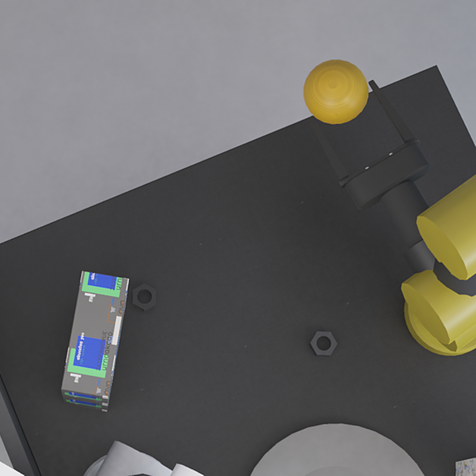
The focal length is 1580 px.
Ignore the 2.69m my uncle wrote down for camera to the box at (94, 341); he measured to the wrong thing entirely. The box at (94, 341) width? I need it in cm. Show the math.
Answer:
Distance ≈ 195.4 cm
Endpoints: (70, 336), (118, 345)
Span in the image = √((118 − 70)² + (345 − 336)²) = 49 px
True span = distance × span in the image / focal length = 195.4 × 49 / 1580 = 6.1 cm
